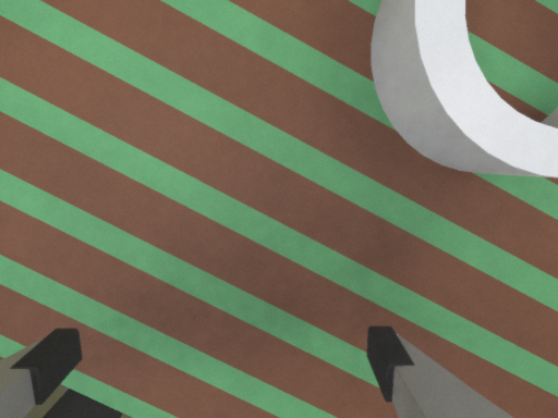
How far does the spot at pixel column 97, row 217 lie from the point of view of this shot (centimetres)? ~15.7 centimeters
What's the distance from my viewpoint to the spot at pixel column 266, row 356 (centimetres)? ~16.6 centimeters
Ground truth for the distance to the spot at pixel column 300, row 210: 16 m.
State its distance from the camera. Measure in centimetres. 16 m can't be right. It looks like about 15.7 centimeters.
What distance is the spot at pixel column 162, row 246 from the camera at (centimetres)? ~15.9 centimeters
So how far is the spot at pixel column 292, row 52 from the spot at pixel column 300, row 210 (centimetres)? ~6.8 centimeters
